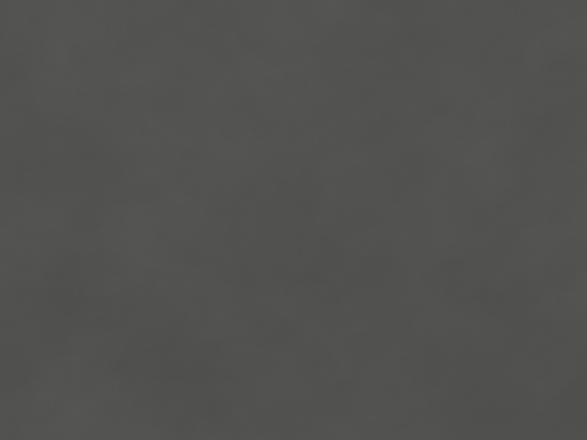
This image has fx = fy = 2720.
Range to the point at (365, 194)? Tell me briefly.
The range from the camera to the point at (365, 194) is 105cm.
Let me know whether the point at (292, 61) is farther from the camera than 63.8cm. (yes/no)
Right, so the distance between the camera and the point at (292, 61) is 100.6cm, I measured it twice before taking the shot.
yes
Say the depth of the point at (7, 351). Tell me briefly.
In camera coordinates, the point at (7, 351) has a depth of 107.8cm.
